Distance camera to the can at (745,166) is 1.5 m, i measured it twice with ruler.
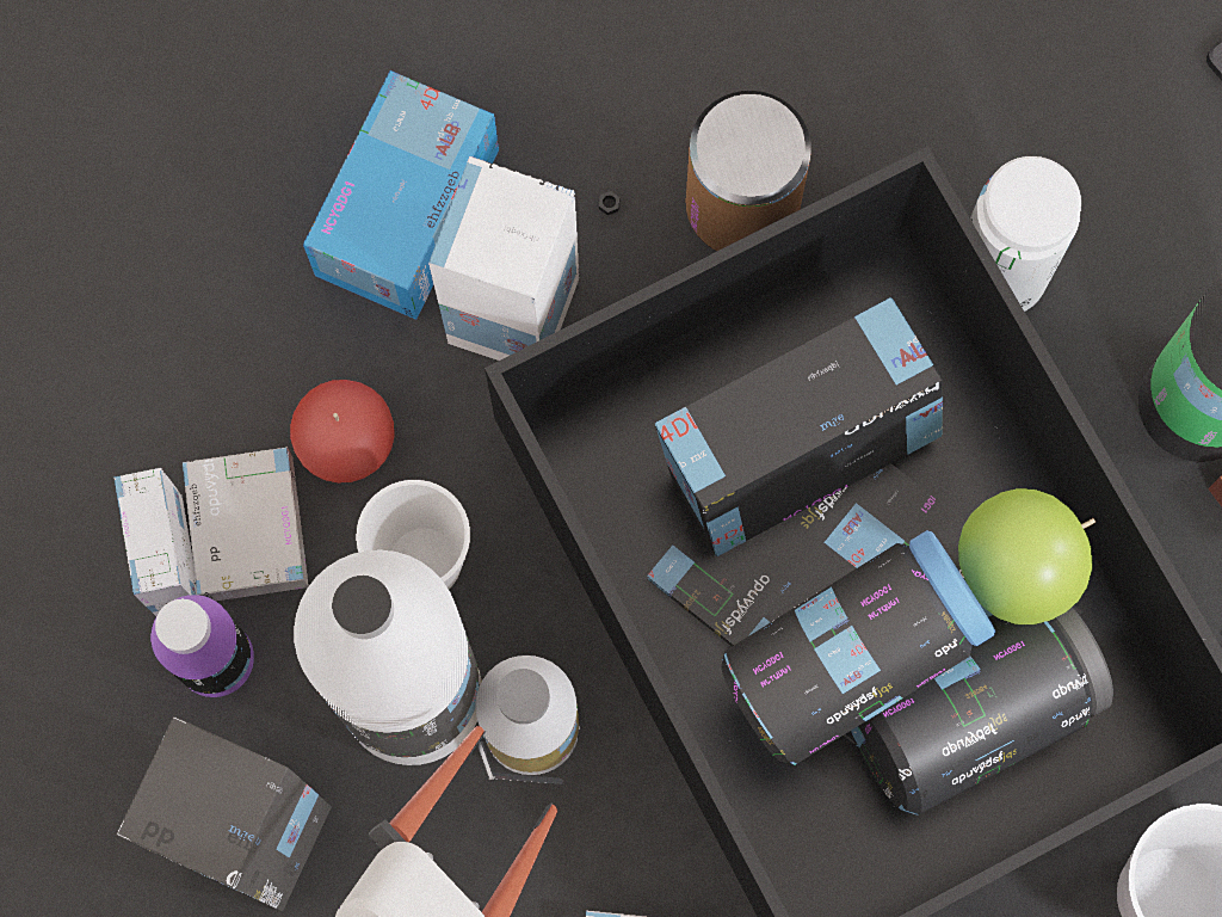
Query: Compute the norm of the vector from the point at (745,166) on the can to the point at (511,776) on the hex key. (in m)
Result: 0.4 m.
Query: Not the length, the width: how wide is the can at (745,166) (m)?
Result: 0.07 m.
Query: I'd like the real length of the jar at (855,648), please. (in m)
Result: 0.14 m.
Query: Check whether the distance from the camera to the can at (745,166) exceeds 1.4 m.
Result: Yep.
